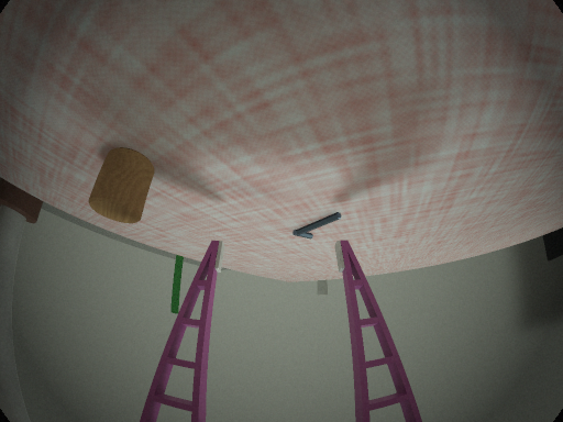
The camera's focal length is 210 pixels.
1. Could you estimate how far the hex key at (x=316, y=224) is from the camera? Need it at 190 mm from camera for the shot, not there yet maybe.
Roughly 173 mm.
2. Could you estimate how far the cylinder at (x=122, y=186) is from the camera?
Roughly 80 mm.
